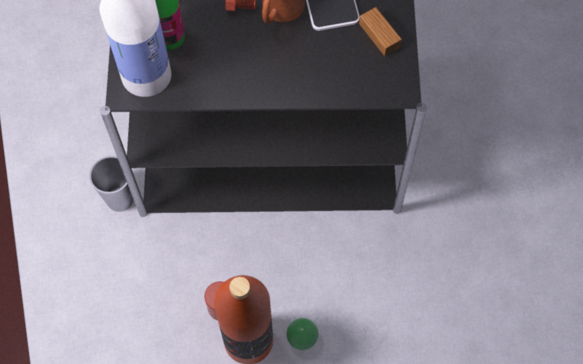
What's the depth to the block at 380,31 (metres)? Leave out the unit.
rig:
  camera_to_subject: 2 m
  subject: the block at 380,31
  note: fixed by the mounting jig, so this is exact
2
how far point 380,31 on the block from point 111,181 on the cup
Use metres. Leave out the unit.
0.8
